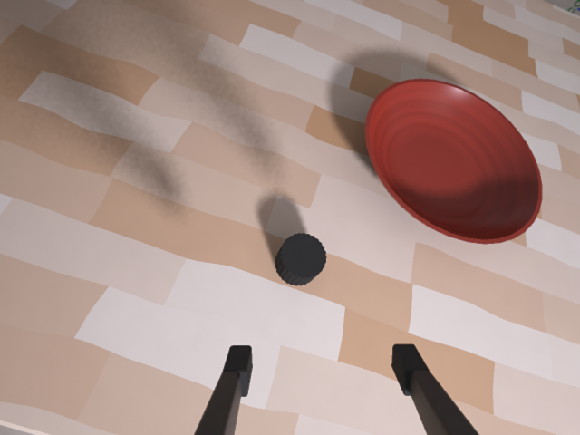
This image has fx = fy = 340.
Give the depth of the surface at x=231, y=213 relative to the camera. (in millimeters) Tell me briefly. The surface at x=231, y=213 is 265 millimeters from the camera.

In camera coordinates, the surface at x=231, y=213 has a depth of 265 millimeters.

